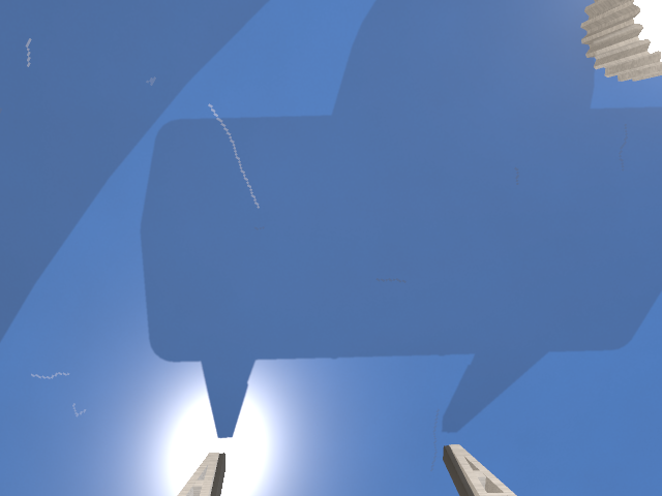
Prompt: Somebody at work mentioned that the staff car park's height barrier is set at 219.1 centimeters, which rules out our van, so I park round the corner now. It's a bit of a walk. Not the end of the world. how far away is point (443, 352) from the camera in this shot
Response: ~16.1 centimeters

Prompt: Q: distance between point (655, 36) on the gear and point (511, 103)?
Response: ~3.6 centimeters

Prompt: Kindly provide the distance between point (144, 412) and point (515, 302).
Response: ~13.1 centimeters

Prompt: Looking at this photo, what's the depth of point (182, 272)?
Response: ~14.8 centimeters

